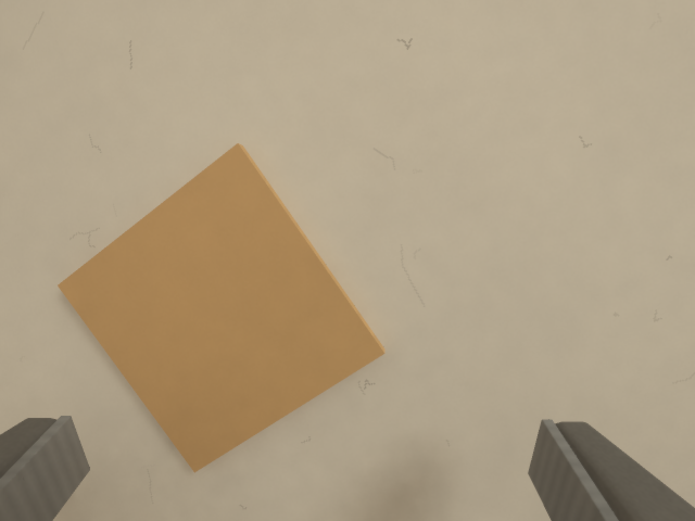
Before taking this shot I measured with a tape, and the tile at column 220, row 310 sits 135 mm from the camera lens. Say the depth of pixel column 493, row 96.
121 mm.
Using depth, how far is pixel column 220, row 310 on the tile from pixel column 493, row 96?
121 mm.
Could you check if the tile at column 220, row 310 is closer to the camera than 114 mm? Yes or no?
No.
